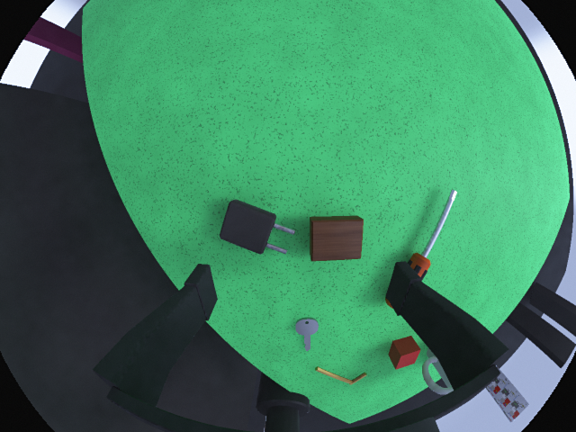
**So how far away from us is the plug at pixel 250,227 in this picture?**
15.9 cm from the camera.

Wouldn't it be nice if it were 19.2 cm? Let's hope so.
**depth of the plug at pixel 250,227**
15.9 cm or so.

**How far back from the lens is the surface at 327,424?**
That's 124.5 cm.

